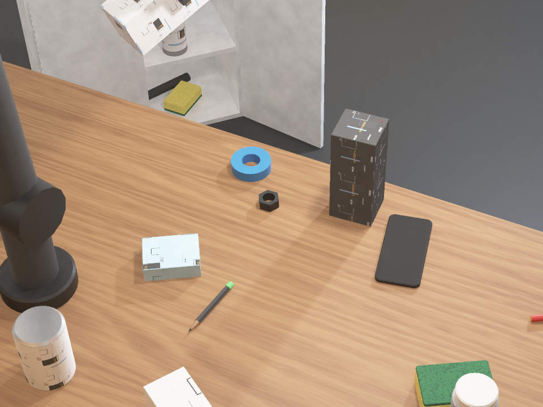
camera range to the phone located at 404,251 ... 1.8 meters
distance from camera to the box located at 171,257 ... 1.8 meters
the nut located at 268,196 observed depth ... 1.9 meters
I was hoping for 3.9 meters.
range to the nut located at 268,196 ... 1.9 meters
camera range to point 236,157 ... 1.9 meters
